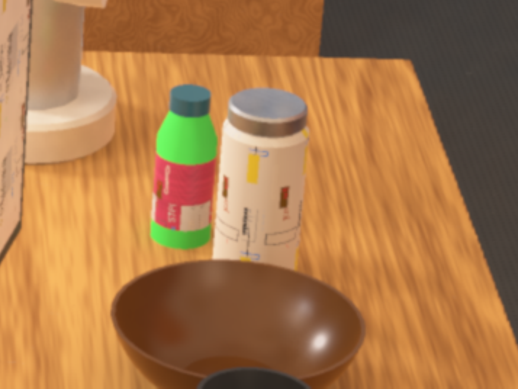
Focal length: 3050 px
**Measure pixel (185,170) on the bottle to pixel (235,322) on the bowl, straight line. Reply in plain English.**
Going straight from pixel (185,170) on the bottle to pixel (235,322) on the bowl covers 15 centimetres.

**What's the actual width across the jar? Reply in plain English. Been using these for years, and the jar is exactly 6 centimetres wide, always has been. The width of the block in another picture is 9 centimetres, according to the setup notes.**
The physical width of the jar comes out to 6 centimetres.

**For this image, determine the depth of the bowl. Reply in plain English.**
The bowl has a depth from the camera of 216 centimetres.

